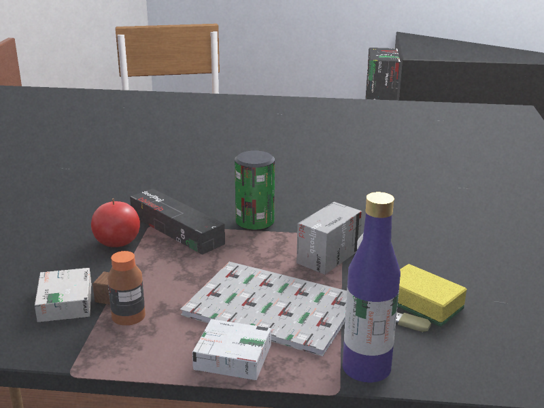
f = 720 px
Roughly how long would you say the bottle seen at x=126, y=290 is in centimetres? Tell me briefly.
Maybe 9.9 cm.

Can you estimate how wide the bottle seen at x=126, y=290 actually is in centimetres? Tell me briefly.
I'd put it at 4.4 cm.

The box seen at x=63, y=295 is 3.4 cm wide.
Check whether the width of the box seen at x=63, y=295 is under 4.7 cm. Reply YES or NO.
YES

